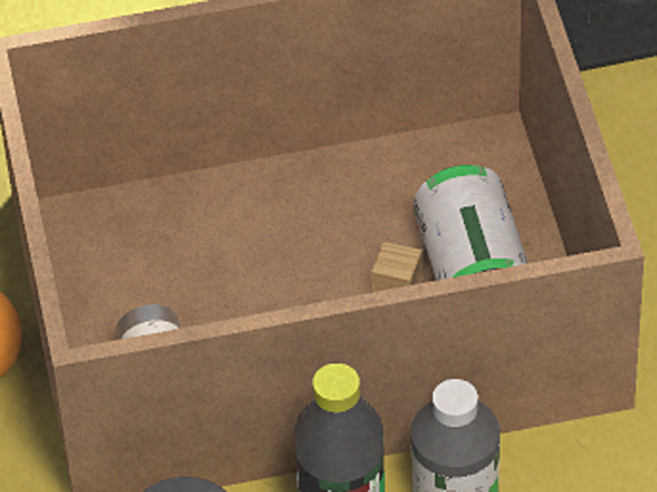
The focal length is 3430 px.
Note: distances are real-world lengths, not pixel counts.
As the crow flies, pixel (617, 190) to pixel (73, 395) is 0.39 meters.
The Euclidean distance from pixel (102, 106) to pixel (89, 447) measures 0.29 meters.
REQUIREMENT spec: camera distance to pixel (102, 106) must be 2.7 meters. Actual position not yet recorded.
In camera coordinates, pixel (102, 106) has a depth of 2.5 meters.
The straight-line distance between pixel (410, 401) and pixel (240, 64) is 0.3 meters.
